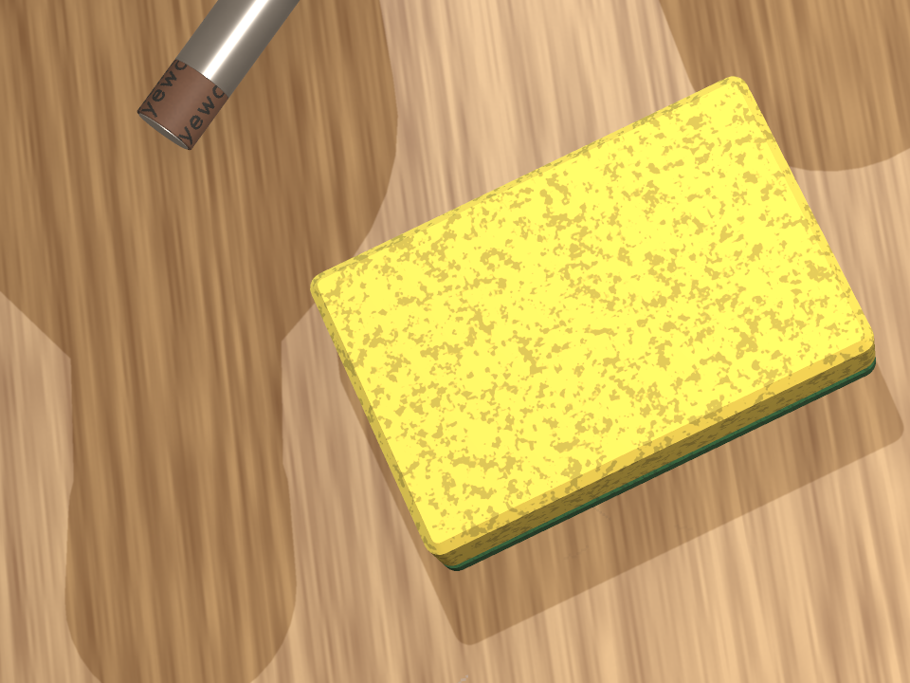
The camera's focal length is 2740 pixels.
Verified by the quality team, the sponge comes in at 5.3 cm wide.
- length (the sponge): 7.8 cm
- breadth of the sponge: 5.3 cm
